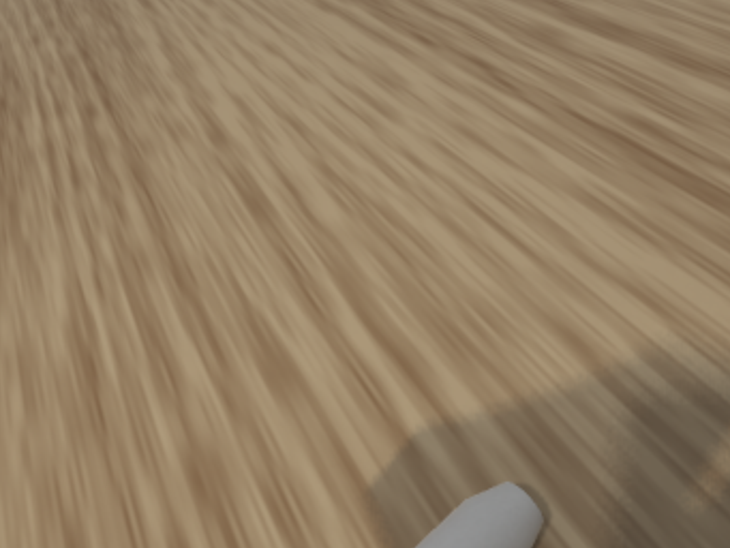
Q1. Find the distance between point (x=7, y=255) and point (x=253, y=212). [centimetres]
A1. approx 8.1 centimeters

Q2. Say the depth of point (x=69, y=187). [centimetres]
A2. It's roughly 28.7 centimeters from the lens.

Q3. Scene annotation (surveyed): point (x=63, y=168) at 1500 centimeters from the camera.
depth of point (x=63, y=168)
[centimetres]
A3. I think there's been a mix-up: it looks like 30 centimeters, not 1500 centimeters.

